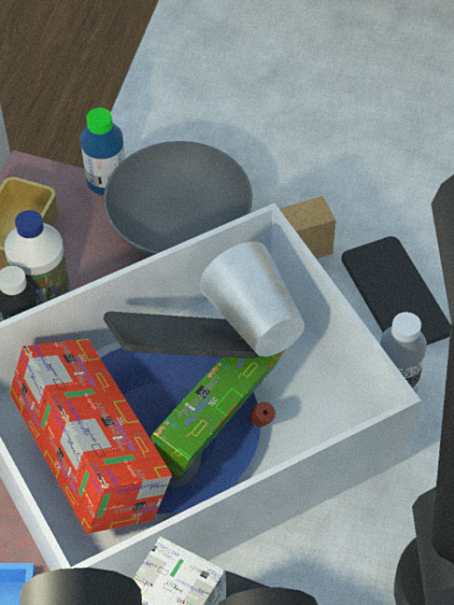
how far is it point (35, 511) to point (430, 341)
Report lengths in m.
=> roughly 0.51 metres
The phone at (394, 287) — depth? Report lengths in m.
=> roughly 1.63 metres
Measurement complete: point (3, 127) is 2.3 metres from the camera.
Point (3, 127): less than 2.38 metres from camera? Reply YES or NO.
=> YES
